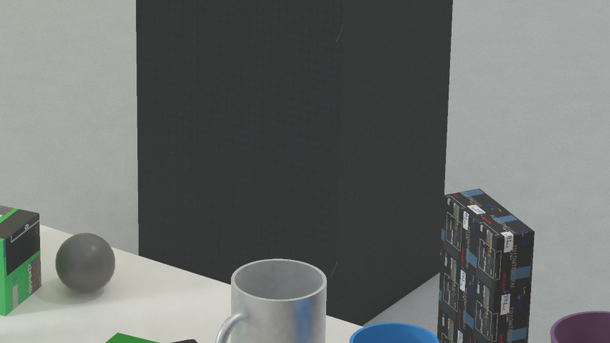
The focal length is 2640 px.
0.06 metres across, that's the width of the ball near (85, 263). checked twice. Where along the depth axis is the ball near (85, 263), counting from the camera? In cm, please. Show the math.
Real span ≈ 6.0 cm (from the question)
Opposite edges: (55, 263), (115, 263)
Apparent span = 115 - 55 = 60 px
Depth = focal length * real span / apparent span = 2640 * 6.0 / 60 = 264.0 cm
